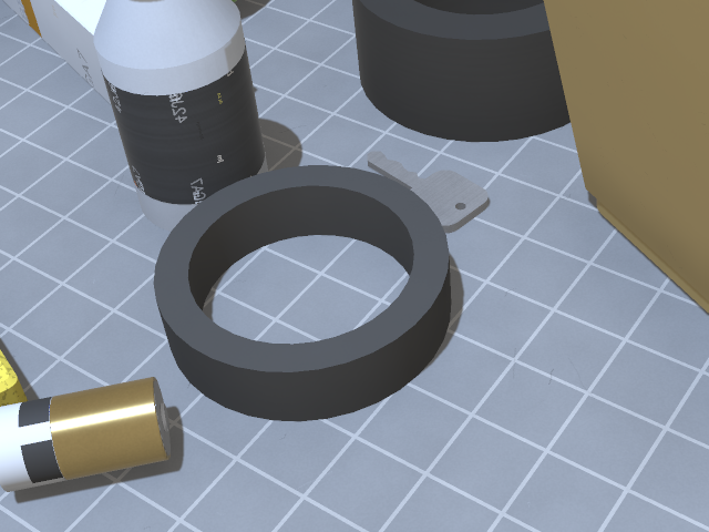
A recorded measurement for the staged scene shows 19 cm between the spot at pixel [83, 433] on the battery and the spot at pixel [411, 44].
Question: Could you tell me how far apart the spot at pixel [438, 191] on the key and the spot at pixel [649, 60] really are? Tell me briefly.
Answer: 13 cm

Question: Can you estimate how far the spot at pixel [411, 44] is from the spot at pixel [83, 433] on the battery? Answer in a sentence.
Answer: You said it's 19 cm.

